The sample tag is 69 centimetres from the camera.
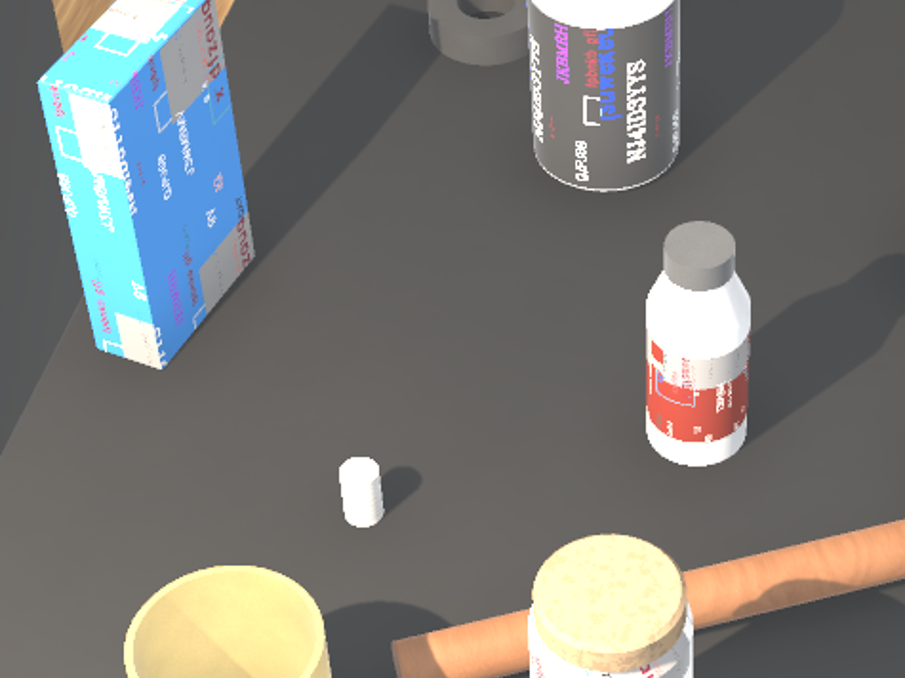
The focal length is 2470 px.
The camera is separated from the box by 108.9 centimetres.
